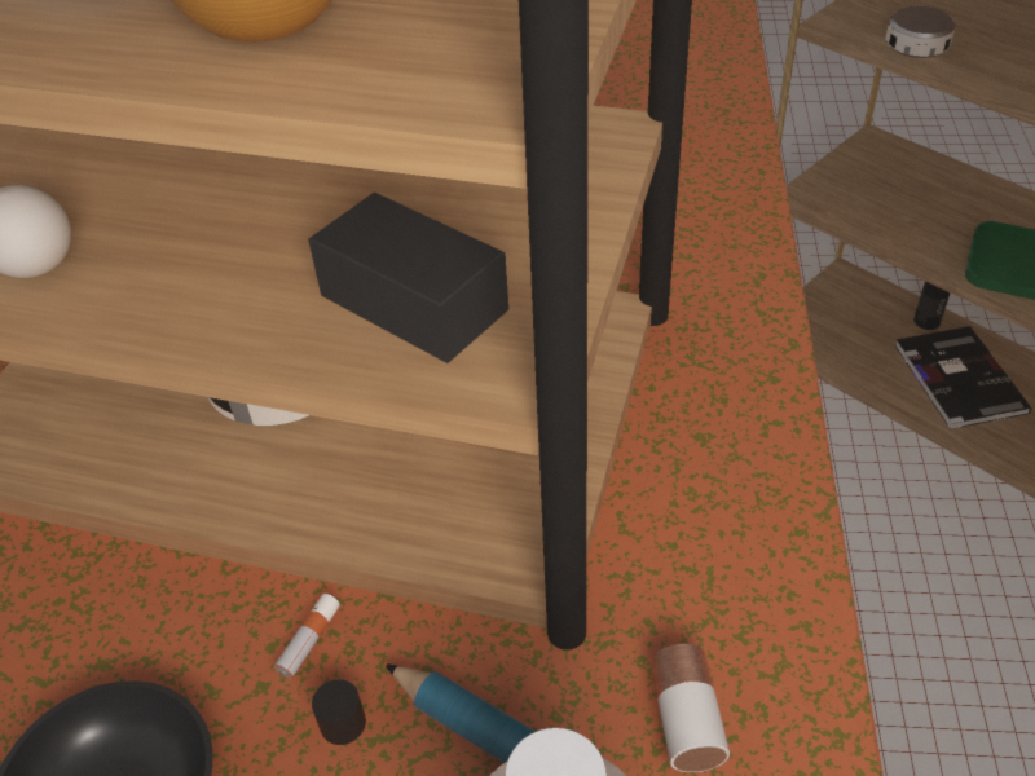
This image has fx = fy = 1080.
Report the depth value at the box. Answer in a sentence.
The depth of the box is 444 millimeters.
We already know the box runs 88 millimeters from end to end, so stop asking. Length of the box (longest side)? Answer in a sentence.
The longest visible dimension of the box is 88 millimeters.
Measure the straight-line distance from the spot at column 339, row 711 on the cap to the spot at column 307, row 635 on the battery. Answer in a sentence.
Measured point to point, the spot at column 339, row 711 on the cap and the spot at column 307, row 635 on the battery are 56 millimeters apart.
